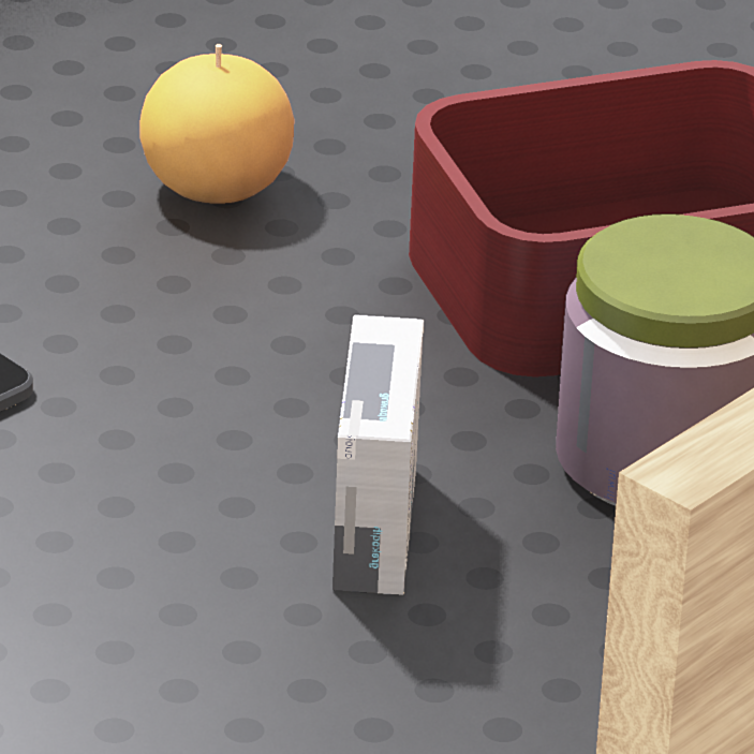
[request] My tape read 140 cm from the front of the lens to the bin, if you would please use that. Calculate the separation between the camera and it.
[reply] 140 cm
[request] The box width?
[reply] About 2 cm
